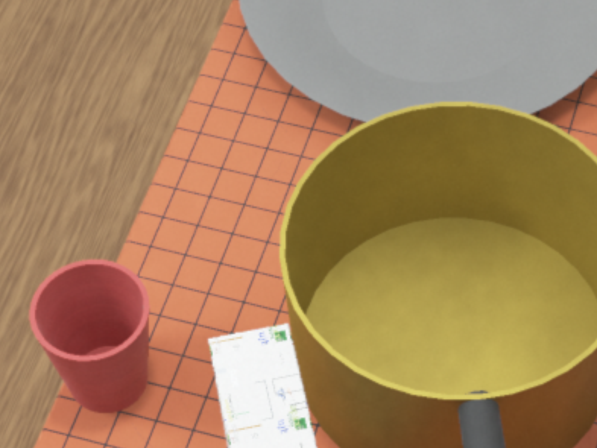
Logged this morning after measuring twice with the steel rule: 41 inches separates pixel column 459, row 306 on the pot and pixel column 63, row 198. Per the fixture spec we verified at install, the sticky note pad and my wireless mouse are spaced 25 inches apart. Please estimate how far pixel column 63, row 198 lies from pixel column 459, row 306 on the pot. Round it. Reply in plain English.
Straight line: 41 inches.
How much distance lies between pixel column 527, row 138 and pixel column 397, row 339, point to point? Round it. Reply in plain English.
6 inches
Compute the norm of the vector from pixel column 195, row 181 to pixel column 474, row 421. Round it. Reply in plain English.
Straight line: 12 inches.
